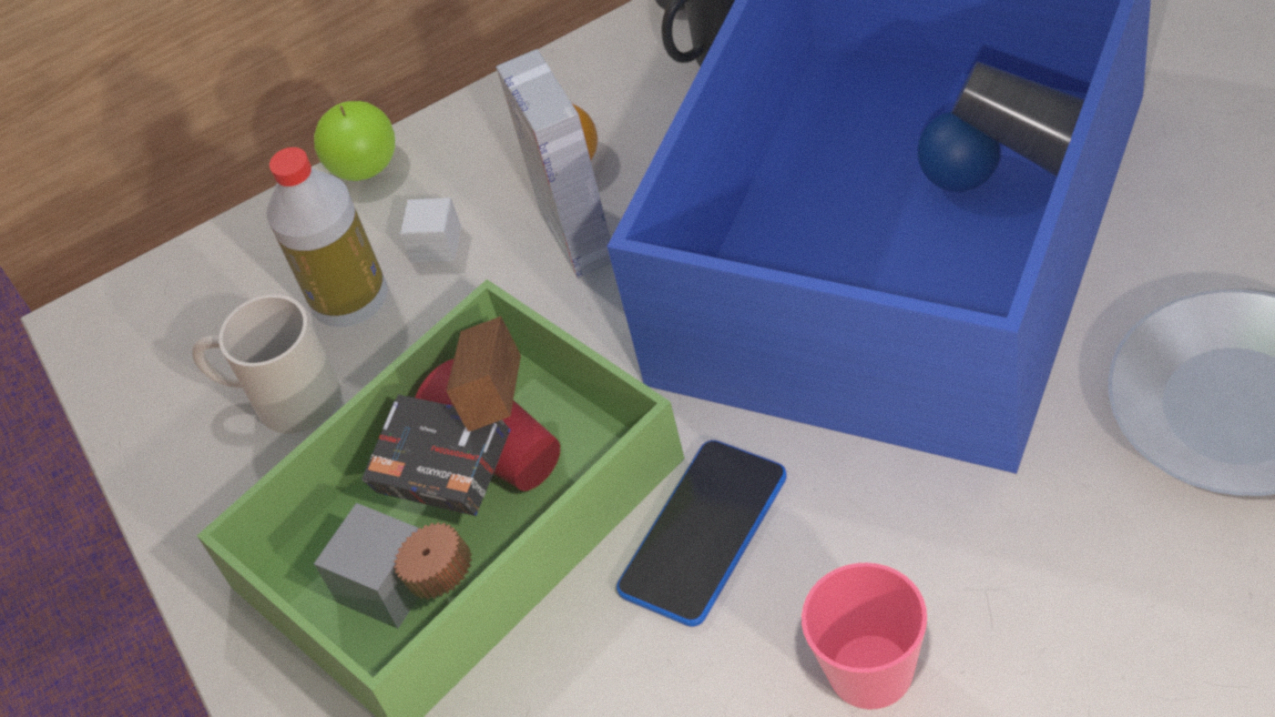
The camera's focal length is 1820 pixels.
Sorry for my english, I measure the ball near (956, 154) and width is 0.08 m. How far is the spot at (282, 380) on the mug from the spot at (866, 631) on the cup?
0.61 m
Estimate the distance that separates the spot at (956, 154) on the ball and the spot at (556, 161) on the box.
0.4 m
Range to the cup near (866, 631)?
1.57 m
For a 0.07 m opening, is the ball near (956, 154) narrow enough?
no
